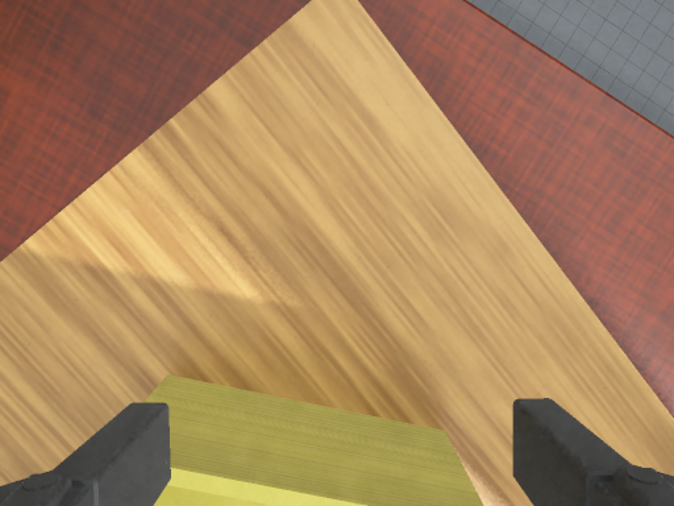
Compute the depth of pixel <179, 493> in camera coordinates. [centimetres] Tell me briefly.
Approximately 22.7cm.
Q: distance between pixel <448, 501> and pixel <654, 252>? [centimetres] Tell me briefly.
approx 14.6cm
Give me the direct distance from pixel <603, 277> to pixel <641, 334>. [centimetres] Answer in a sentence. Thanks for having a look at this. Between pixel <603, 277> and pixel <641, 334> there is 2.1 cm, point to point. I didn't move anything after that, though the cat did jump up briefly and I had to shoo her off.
It's 2.1cm.
